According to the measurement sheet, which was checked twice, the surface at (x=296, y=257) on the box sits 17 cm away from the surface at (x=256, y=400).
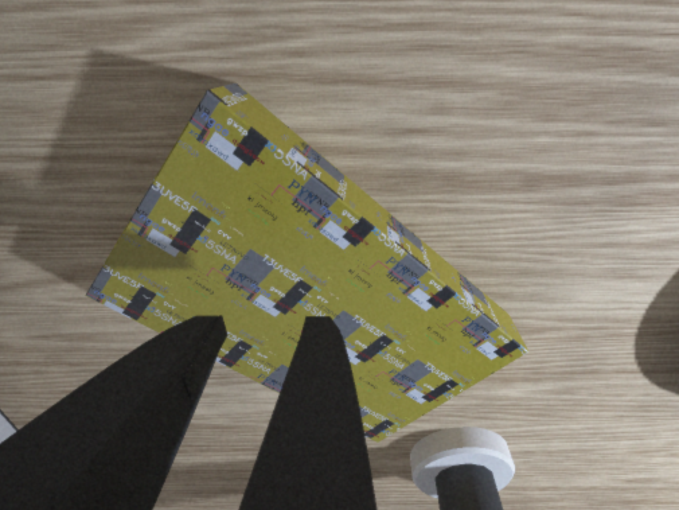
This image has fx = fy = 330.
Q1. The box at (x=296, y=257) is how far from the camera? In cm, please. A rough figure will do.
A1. 16

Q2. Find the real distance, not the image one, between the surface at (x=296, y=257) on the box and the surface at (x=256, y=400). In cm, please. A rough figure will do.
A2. 17

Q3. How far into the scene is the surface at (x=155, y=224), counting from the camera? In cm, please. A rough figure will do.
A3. 15

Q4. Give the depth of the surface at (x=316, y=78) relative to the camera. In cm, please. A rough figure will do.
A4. 14

